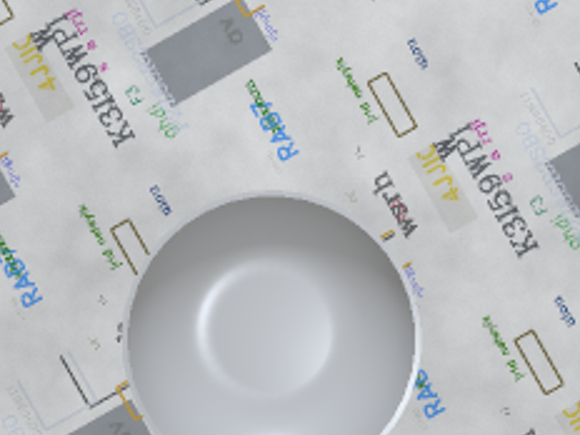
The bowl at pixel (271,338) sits 15.8 in from the camera.
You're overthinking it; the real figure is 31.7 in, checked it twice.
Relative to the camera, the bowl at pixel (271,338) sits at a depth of 31.7 in.
